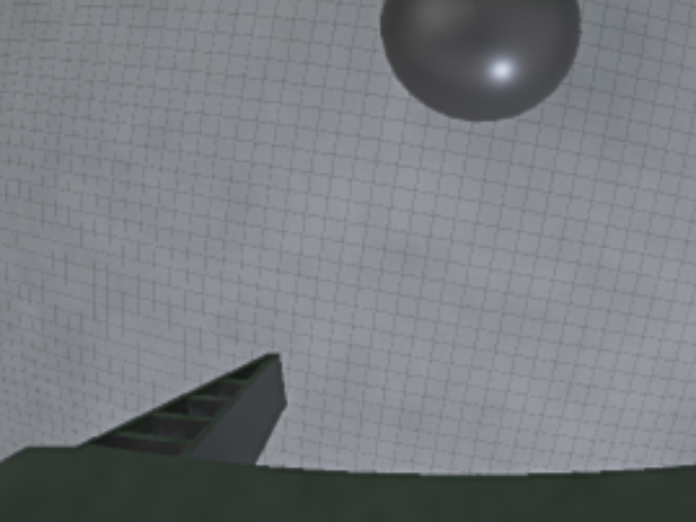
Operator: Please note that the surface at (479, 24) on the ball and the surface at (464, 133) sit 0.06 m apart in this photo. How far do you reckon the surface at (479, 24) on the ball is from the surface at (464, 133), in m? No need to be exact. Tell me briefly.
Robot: 0.06 m
